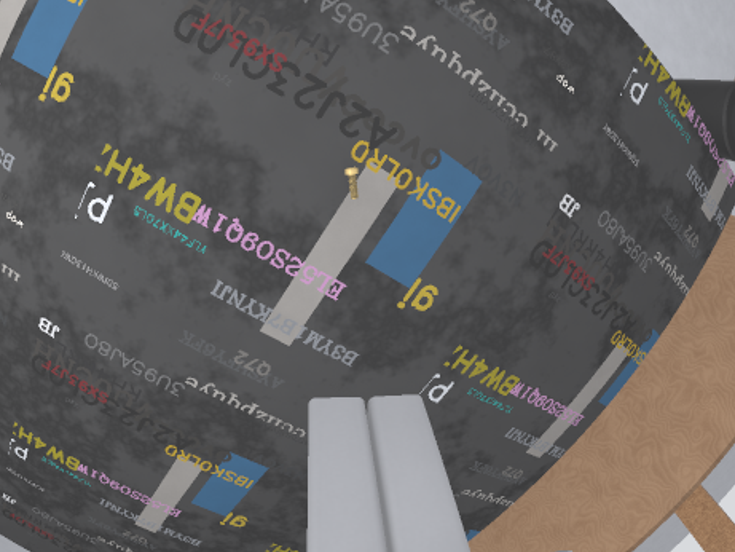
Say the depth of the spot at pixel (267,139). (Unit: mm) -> 289 mm
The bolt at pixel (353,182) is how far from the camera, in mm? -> 304 mm
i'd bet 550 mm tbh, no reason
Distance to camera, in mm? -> 304 mm
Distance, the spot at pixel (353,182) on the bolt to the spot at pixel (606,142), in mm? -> 233 mm
